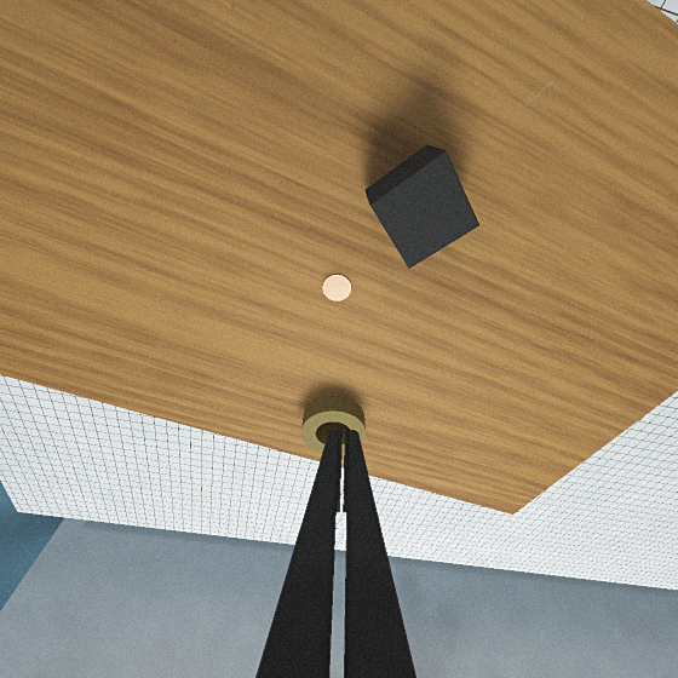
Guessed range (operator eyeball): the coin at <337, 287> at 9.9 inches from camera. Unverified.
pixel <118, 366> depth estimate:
11 inches
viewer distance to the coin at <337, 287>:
9.3 inches
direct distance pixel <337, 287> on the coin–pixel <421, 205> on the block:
3.4 inches
